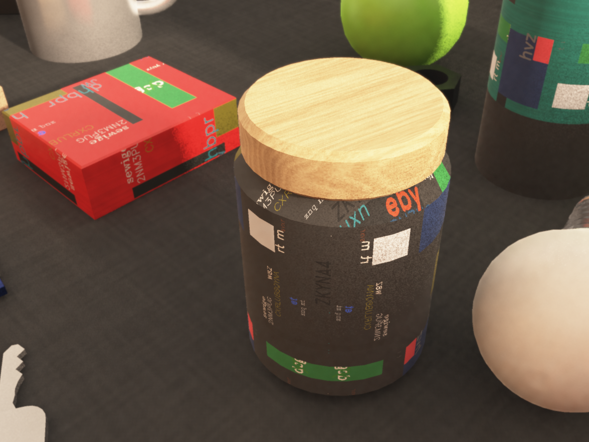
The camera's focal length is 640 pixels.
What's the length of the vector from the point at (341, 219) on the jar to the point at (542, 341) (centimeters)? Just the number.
6.8
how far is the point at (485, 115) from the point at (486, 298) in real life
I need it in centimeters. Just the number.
13.5
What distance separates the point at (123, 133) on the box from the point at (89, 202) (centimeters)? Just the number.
3.6
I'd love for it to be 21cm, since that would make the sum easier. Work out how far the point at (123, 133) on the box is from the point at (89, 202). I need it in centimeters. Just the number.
3.6
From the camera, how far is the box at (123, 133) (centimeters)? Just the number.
29.5
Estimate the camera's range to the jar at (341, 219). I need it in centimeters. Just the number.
16.4
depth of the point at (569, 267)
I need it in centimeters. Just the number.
18.1
